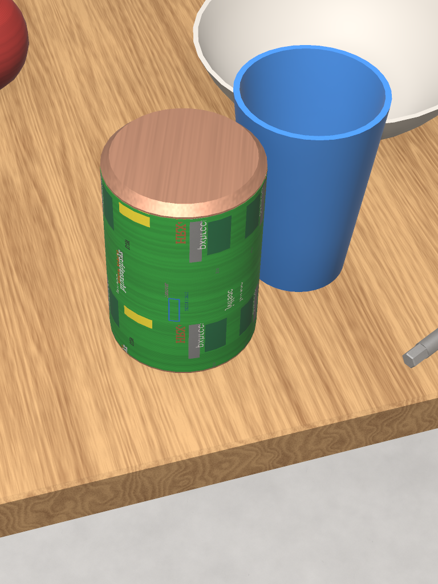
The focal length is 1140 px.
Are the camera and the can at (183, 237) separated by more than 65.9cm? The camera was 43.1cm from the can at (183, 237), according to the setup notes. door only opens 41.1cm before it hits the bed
No
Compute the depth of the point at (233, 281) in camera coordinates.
It's 45.8cm away.
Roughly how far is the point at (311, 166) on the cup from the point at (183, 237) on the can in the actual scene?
Straight line: 6.8cm.
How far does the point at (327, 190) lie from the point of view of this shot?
47.6cm from the camera.
